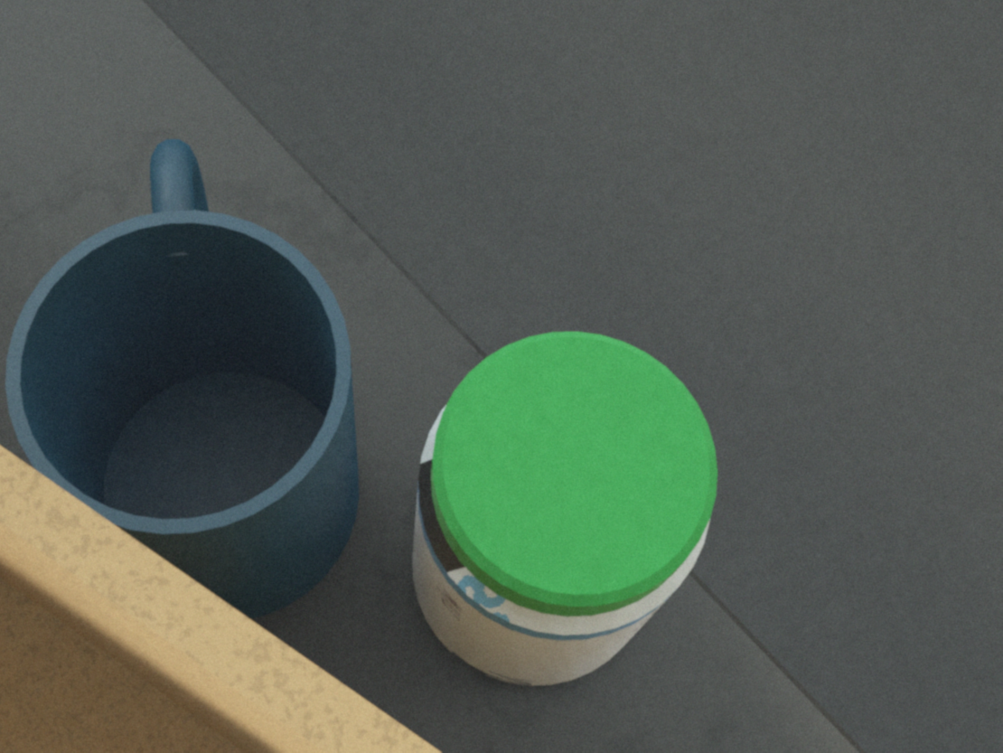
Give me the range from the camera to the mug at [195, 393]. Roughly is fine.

The mug at [195, 393] sits about 0.41 m away.

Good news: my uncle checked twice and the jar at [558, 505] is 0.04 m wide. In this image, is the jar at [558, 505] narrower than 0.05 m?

yes

